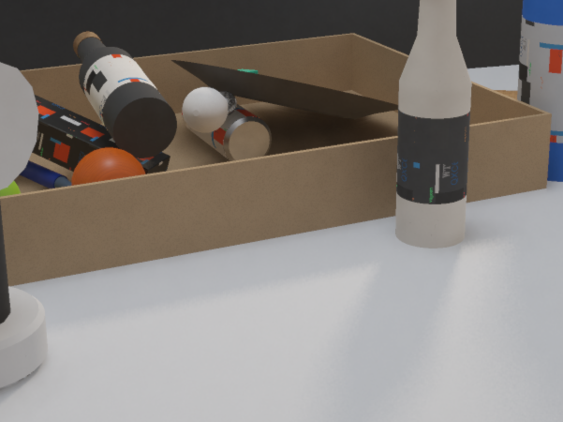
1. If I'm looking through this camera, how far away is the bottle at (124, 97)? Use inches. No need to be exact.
Around 40 inches.
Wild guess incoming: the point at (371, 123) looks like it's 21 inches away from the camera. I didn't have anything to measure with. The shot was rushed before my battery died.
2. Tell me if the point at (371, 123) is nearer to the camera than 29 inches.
Nope
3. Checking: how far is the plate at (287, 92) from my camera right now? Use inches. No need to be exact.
I'd estimate 45 inches.
